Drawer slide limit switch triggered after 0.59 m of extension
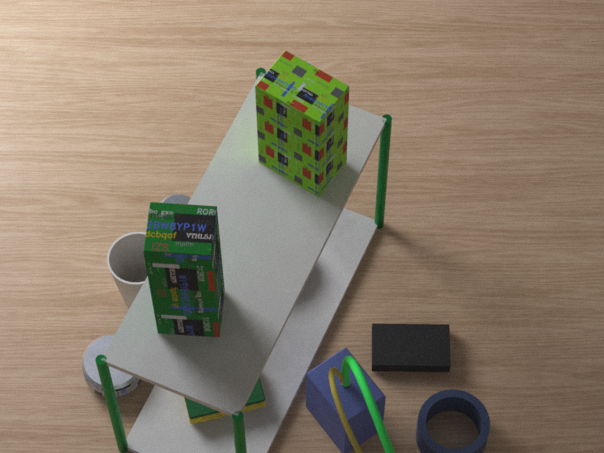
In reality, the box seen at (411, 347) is 0.07 m wide.
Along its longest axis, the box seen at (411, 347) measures 0.11 m.
